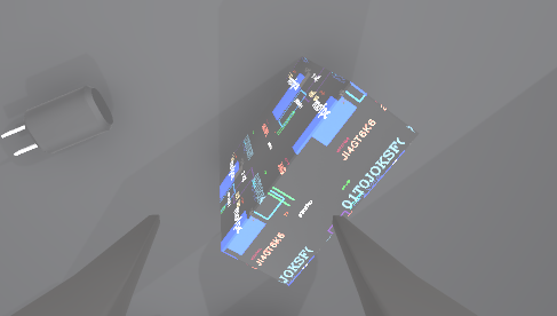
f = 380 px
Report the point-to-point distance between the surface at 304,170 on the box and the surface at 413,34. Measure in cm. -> They're about 13.8 centimetres apart.
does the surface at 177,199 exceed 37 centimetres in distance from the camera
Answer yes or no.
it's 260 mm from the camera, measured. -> No.
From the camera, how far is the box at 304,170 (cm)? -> 16.4 centimetres.
